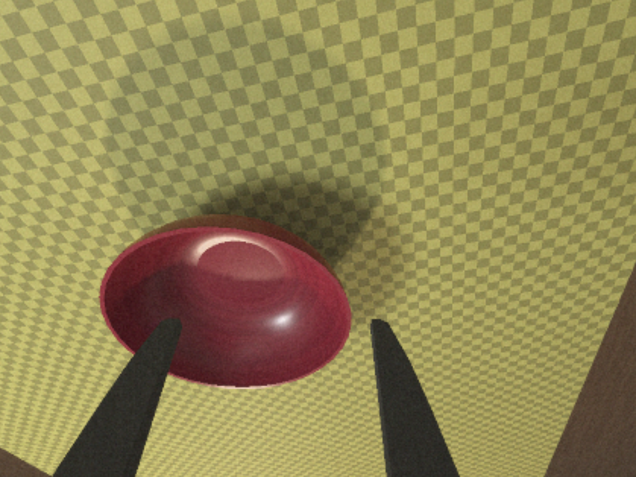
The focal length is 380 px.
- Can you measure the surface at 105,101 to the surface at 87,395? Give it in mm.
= 360
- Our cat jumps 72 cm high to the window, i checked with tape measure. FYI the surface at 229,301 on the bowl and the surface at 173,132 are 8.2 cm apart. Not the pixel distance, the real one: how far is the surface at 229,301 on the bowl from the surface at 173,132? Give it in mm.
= 82
